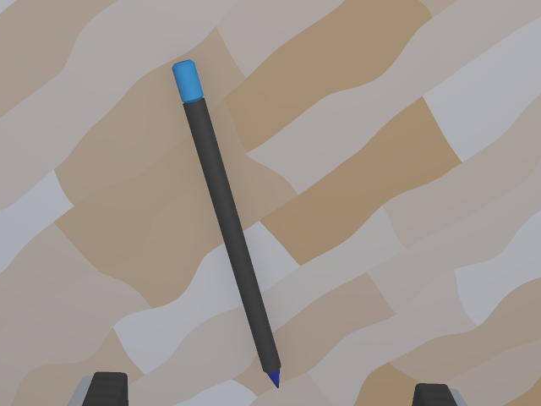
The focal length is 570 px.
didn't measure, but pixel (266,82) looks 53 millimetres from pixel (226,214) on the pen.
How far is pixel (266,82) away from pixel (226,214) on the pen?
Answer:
Approx. 45 millimetres
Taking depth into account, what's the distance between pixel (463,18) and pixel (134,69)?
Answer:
Approx. 105 millimetres
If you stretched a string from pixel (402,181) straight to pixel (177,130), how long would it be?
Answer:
Approx. 78 millimetres
